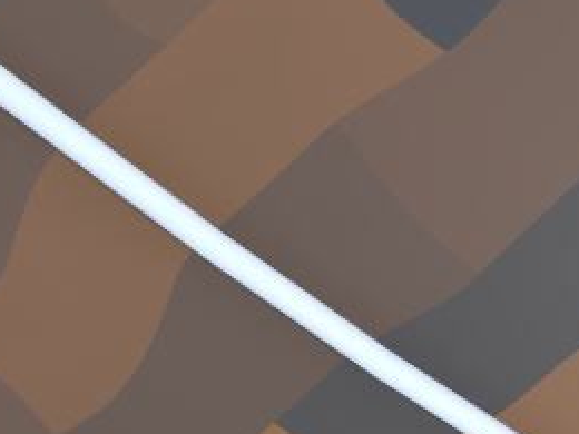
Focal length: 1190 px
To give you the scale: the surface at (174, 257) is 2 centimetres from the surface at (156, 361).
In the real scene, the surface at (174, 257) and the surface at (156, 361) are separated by 2 centimetres, point to point.
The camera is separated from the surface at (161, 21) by 20 centimetres.
